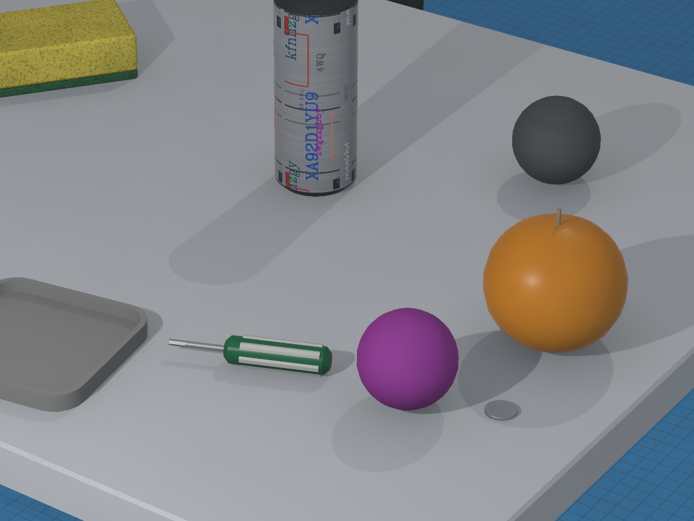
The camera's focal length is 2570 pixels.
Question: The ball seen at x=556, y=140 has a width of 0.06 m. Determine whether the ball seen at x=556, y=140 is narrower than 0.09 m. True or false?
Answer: true

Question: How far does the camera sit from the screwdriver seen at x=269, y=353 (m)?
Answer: 1.58 m

